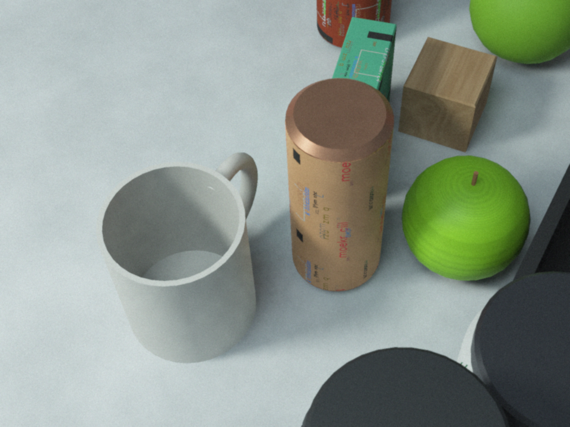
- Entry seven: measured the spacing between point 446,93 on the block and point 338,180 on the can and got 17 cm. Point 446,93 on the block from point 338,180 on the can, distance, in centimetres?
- Taking depth into account, point 446,93 on the block and point 338,180 on the can are 17 cm apart.
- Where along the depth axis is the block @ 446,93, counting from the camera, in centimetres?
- The range from the camera to the block @ 446,93 is 61.1 cm.
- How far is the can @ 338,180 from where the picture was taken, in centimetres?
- The can @ 338,180 has a depth from the camera of 47.8 cm.
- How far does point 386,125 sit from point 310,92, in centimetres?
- Between point 310,92 and point 386,125, the distance is 4.7 cm.
